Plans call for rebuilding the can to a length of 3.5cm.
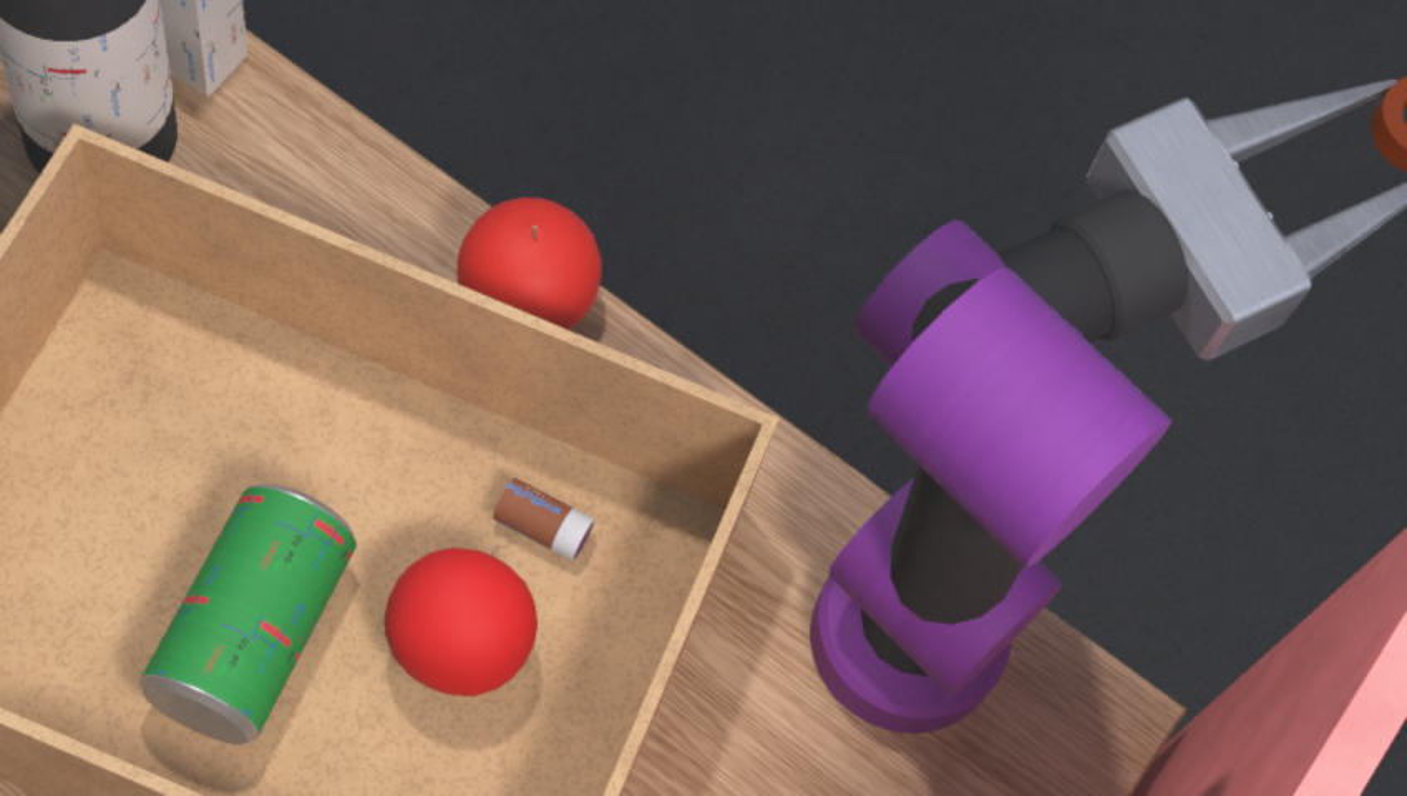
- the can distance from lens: 109cm
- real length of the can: 13.1cm
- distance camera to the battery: 117.7cm
